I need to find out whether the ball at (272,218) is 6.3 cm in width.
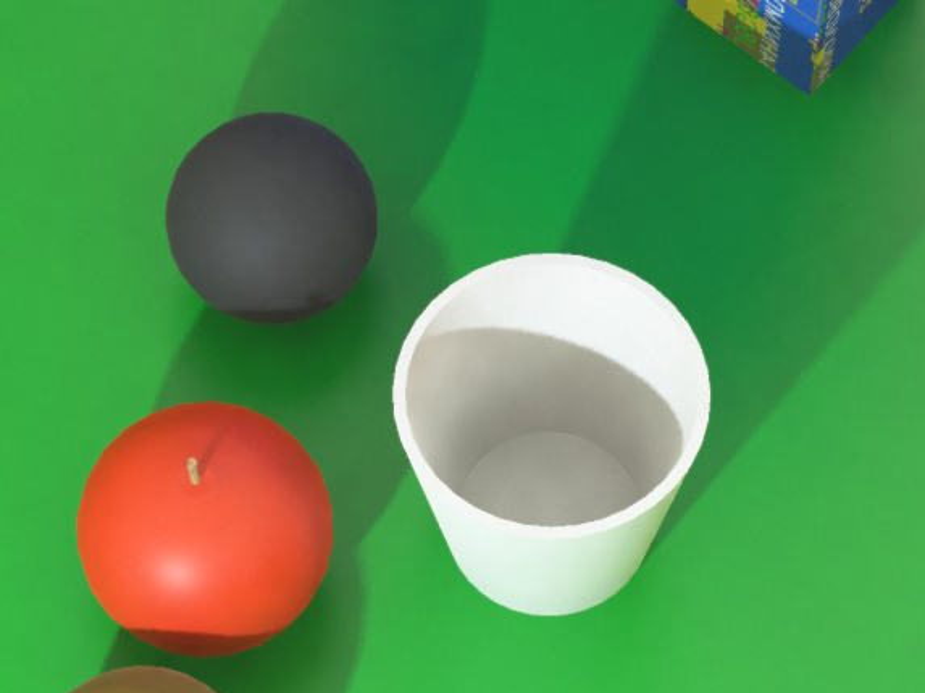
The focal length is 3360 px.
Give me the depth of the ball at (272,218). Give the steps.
Real size: about 5.6 cm
Endpoints: (165, 218), (376, 218)
Apparent size = 376 - 165 = 211 px
Depth = focal length * real size / apparent size = 3360 * 5.6 / 211 = 89.2 cm
